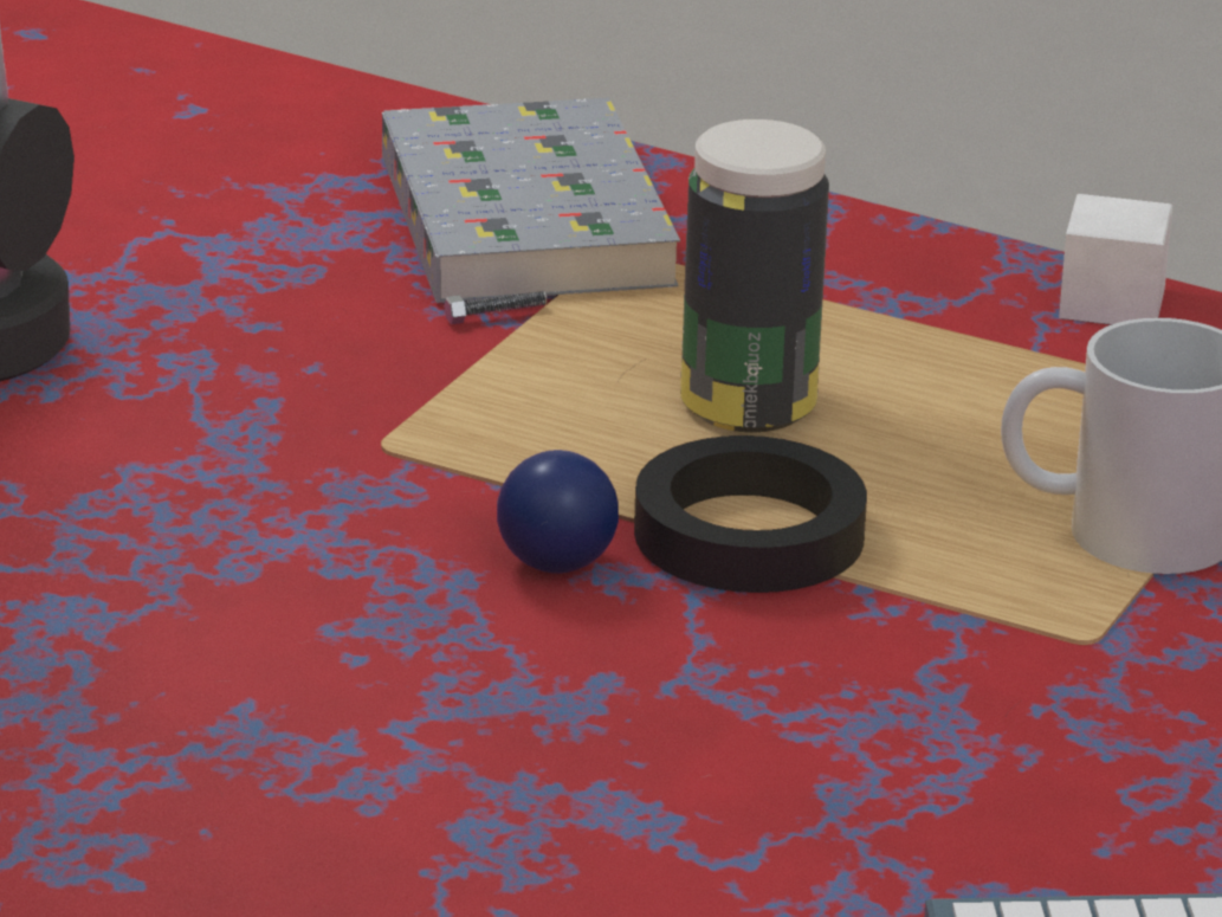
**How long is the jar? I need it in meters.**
0.15 meters

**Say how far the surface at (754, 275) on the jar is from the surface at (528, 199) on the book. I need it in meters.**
0.25 meters

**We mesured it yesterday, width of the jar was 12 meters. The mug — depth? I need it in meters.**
1.9 meters

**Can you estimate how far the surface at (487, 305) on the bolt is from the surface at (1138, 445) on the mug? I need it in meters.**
0.39 meters

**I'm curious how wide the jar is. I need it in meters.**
That 12 meters doesn't fit this picture. I'd estimate 0.07 meters.

